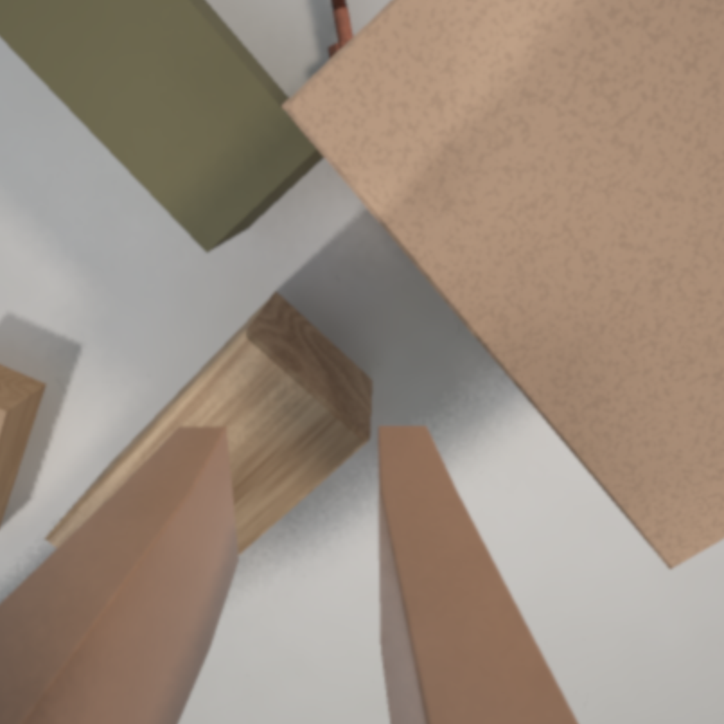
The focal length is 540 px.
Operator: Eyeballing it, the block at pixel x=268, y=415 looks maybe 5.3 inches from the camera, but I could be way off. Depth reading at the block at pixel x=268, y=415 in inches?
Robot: roughly 6.3 inches
